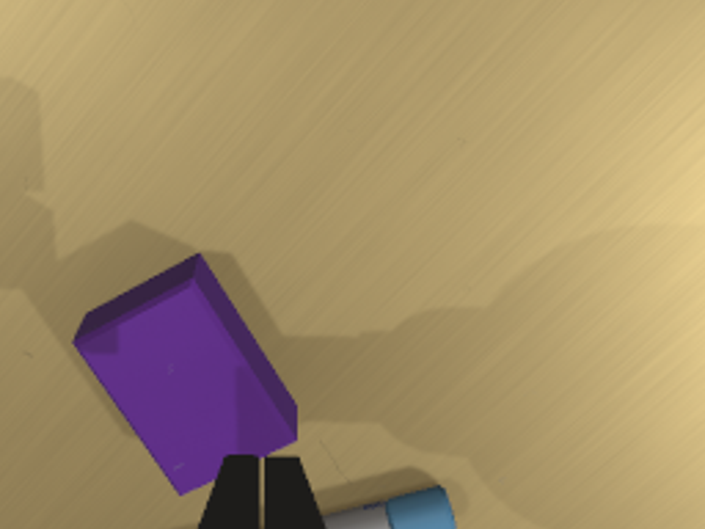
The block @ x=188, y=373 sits 0.197m from the camera.
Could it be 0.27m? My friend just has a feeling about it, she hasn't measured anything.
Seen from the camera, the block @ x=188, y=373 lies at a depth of 0.197m.
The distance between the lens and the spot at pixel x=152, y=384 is 0.198m.
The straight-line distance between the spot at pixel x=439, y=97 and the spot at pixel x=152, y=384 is 0.079m.
